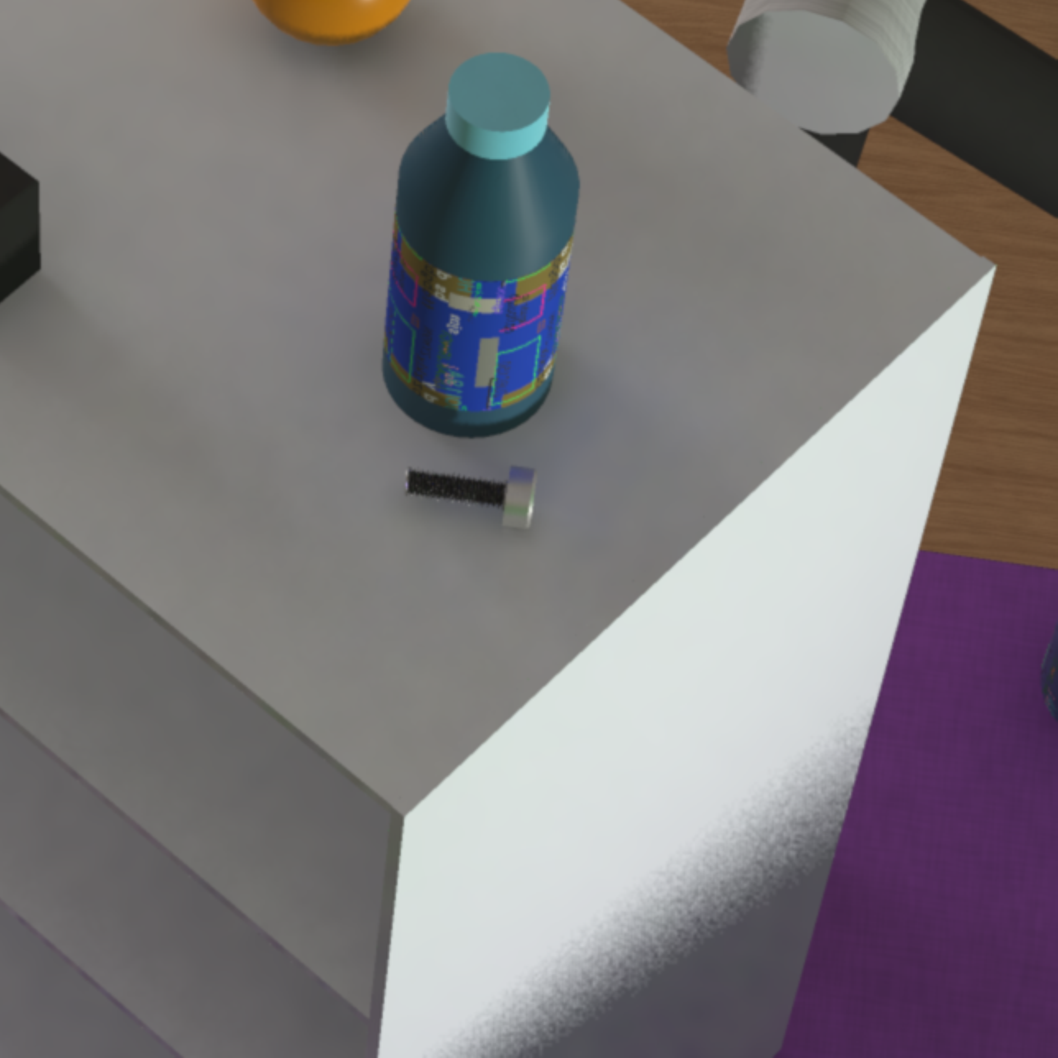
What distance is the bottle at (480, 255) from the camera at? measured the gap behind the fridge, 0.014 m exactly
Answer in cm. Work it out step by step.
Actual size ≈ 5.4 cm
Edge pixels: (393, 233), (569, 257)
Size in pixels = √((569 − 393)² + (257 − 233)²) = 178 px
Focal length ≈ 4460 px
Distance from the camera = focal length × actual size ÷ size in pixels = 4460 × 5.4 ÷ 178 = 135.3 cm
